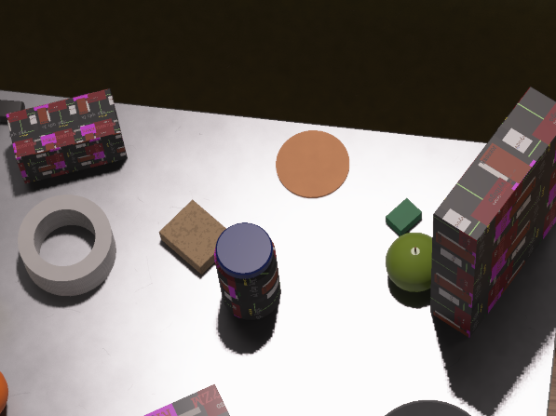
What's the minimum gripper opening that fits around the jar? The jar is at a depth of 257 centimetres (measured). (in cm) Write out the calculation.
Distance from the camera = 257.0 cm (from the question)
Edge pixels: (218, 277), (277, 265)
Apparent size = sqrt((277 - 218)^2 + (277 - 265)^2) = 60 px
Focal length: about 2210 px
Real size = distance from the camera * apparent size / focal length = 257.0 * 60 / 2210 = 7.0 cm
